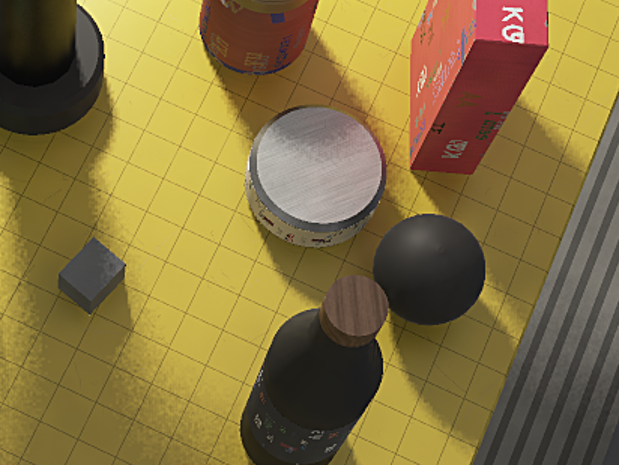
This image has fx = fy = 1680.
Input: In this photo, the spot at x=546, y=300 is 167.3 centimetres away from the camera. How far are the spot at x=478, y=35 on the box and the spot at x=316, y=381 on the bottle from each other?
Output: 17.5 centimetres.
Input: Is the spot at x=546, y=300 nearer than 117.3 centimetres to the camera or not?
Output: No.
